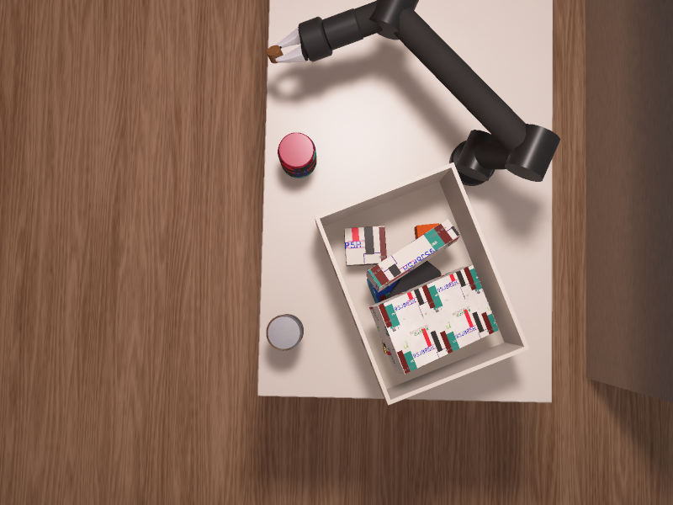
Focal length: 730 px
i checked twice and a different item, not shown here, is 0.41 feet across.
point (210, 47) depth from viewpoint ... 8 feet.
